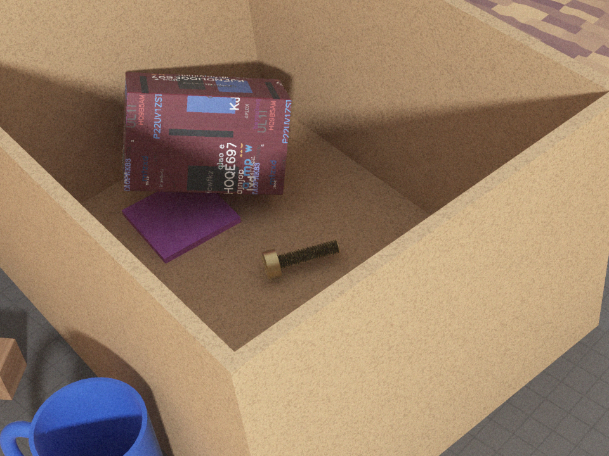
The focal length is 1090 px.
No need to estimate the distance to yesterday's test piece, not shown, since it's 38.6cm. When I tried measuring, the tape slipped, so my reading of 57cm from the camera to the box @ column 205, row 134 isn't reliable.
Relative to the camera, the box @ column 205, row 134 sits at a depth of 86.5cm.
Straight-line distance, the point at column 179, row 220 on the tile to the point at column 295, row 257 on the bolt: 11.5cm.
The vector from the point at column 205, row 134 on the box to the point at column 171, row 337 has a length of 31.2cm.
